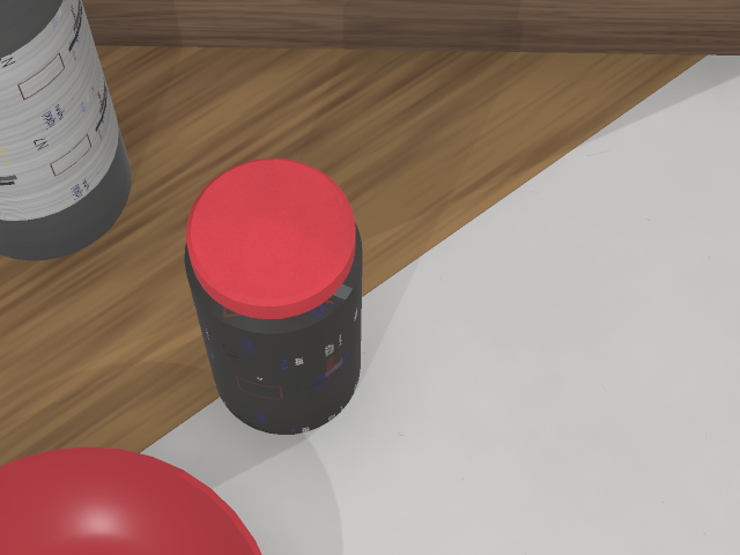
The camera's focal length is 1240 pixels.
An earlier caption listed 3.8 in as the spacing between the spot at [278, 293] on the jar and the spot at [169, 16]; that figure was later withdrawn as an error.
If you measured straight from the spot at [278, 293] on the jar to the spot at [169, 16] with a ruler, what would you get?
The vector from the spot at [278, 293] on the jar to the spot at [169, 16] has a length of 9.9 in.
